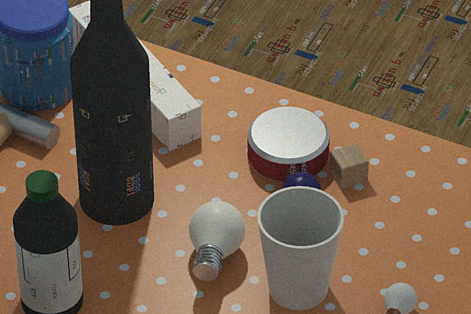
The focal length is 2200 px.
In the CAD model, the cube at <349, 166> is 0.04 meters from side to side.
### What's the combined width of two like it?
Going by the figure you gave, it's 0.08 meters.

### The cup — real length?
0.12 meters end to end.

